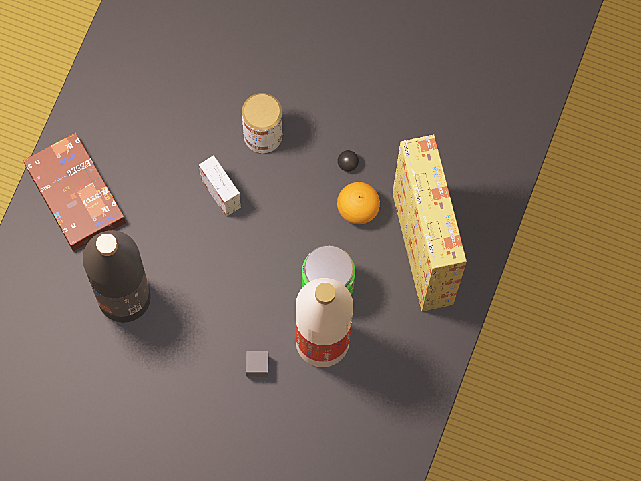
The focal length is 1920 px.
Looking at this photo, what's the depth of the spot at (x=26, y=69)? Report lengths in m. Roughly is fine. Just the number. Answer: 4.2
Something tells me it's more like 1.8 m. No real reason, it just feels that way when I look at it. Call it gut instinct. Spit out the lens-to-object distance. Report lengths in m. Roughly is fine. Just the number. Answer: 4.2
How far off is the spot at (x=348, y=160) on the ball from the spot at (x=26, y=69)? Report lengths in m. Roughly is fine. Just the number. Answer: 1.2
